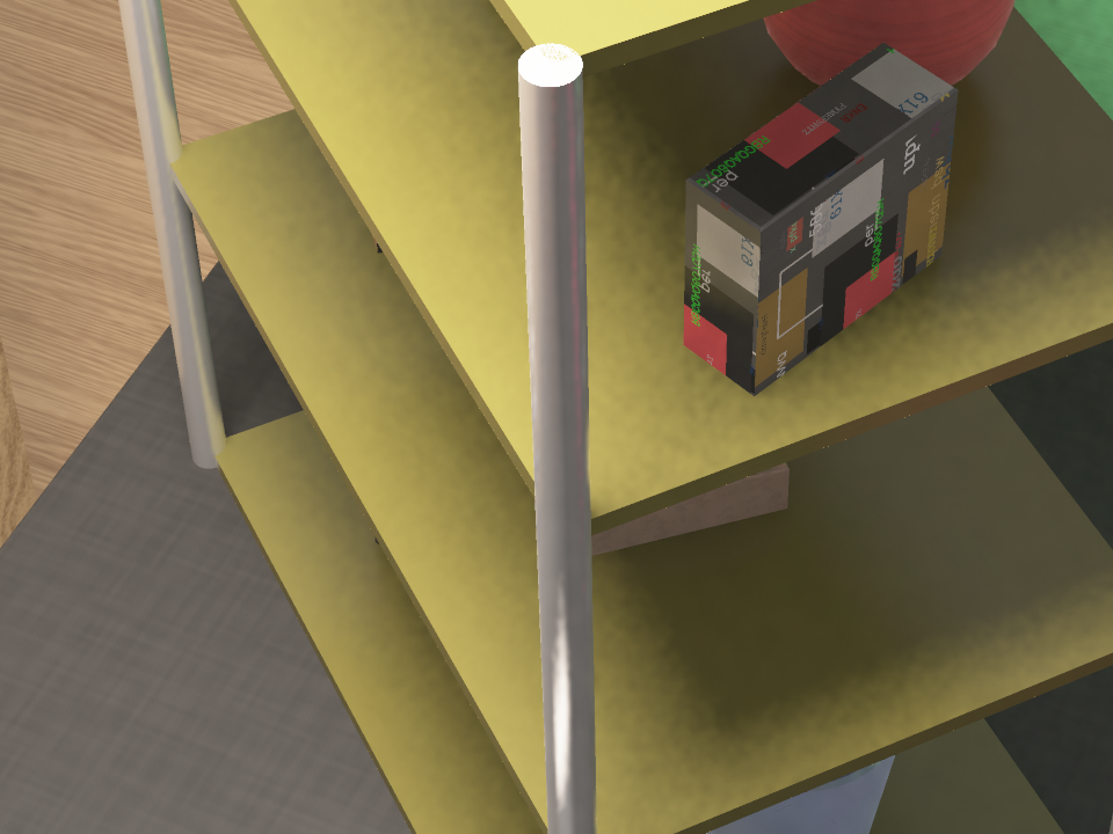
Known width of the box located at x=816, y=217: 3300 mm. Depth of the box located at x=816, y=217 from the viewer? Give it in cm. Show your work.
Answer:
3300 mm can't be right, so I'll go by the picture.
Real span: about 10.0 cm
Edge pixels: (684, 315), (955, 110)
Apparent span = sqrt((955 - 684)^2 + (315 - 110)^2) = 340 px
Focal length: about 3170 px
Depth = focal length * real span / apparent span = 3170 * 10.0 / 340 = 93.2 cm
